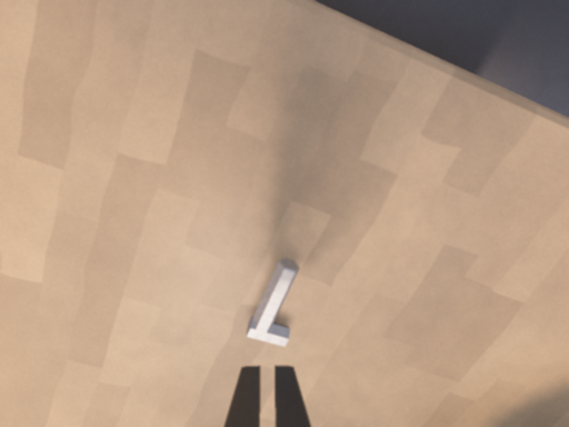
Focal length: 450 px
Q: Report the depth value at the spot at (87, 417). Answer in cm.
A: 18.9 cm
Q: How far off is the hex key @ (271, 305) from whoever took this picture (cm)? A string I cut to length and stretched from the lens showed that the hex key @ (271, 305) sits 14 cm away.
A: 14 cm
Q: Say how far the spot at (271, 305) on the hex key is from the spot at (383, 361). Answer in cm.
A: 5.1 cm
